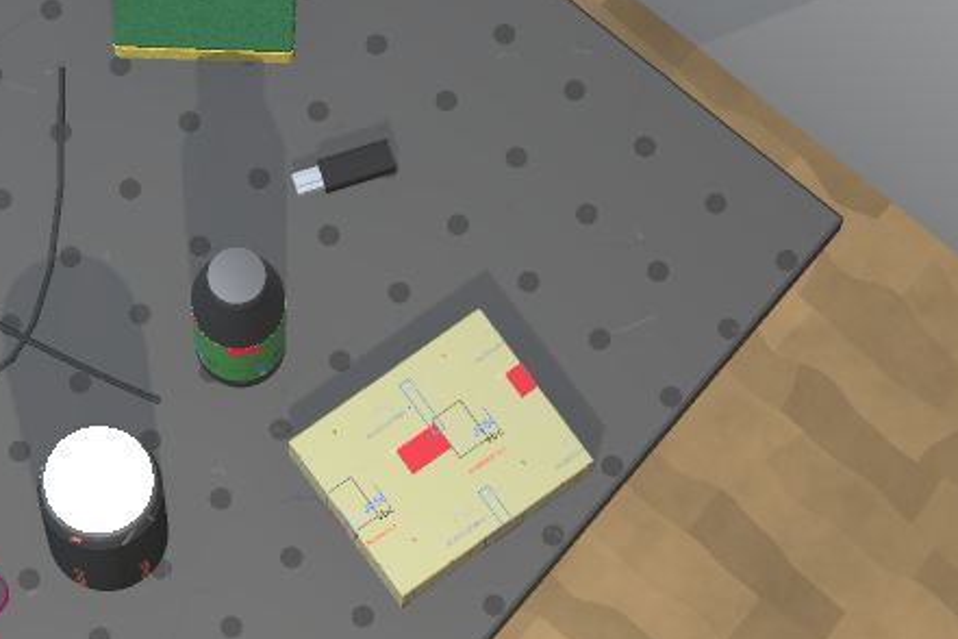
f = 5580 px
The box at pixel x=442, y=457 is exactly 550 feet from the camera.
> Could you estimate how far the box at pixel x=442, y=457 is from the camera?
550 feet can't be right. It looks like about 9.7 feet.
